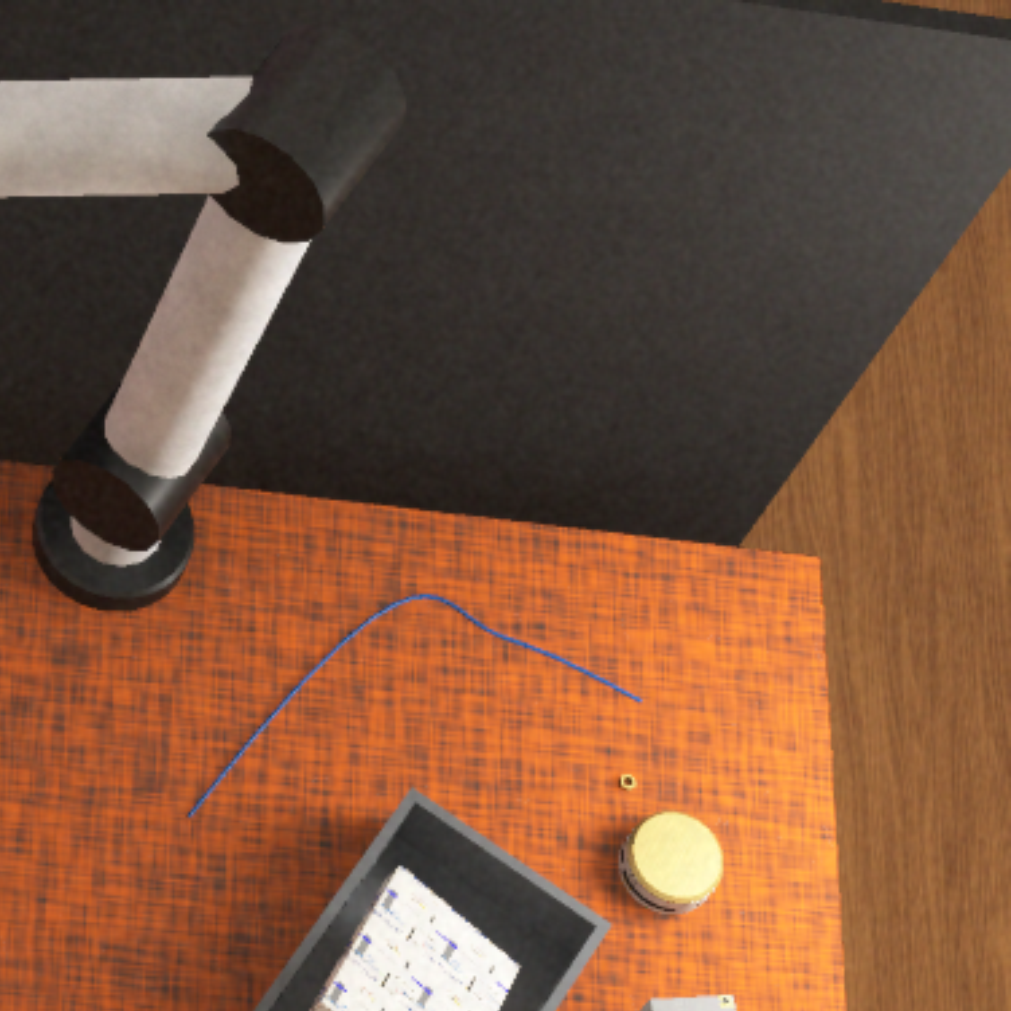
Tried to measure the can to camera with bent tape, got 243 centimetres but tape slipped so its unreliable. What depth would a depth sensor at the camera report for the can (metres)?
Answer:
~3.04 m
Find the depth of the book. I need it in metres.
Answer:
~2.88 m
